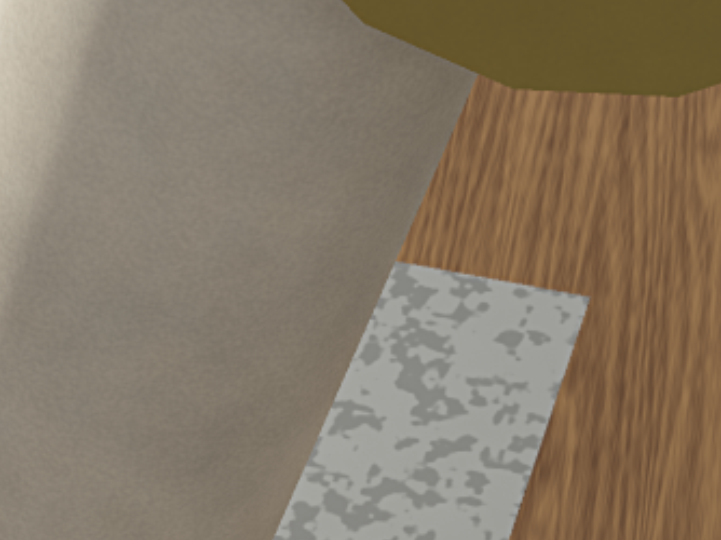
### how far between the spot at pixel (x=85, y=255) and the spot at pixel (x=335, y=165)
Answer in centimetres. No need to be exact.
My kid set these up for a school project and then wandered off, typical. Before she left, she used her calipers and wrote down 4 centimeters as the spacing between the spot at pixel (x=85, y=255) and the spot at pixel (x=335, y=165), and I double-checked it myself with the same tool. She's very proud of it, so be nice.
The stated value is 4 centimeters.

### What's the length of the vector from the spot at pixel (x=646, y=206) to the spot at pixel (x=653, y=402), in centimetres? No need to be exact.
I get 9 centimeters.

